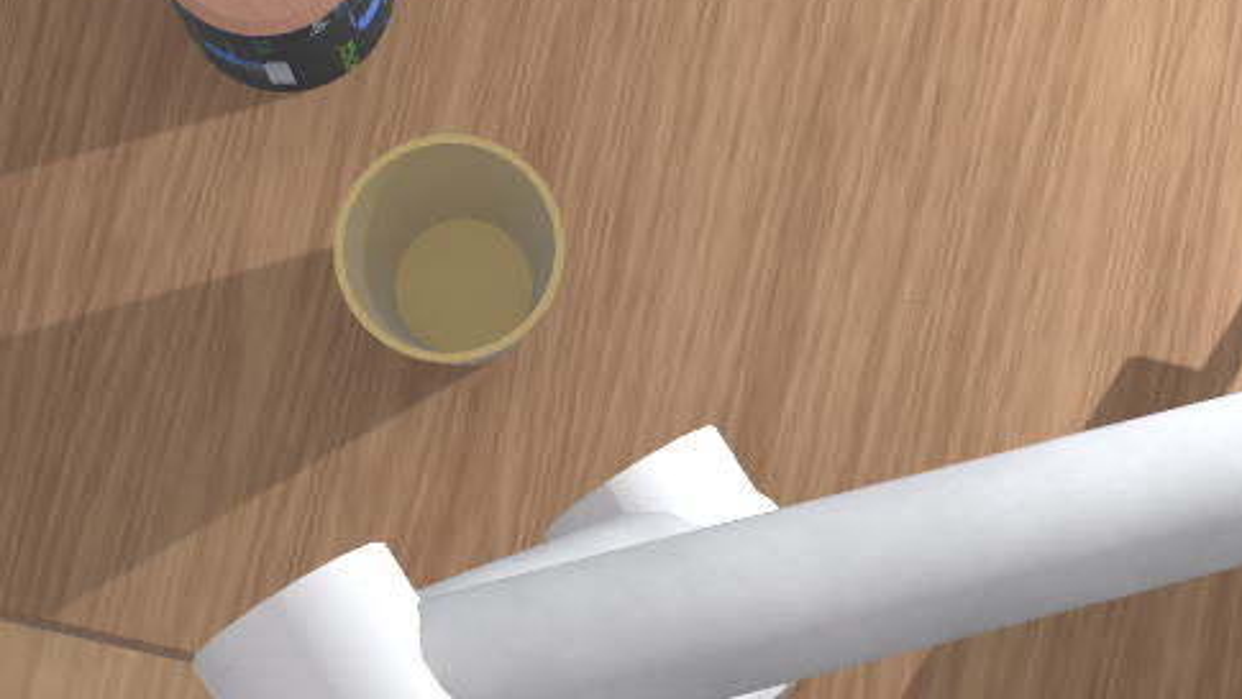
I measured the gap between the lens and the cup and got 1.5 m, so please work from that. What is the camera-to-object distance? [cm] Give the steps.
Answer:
Depth = 150.0 cm (your figure)
No estimate is needed, so the answer is 150.0 cm.
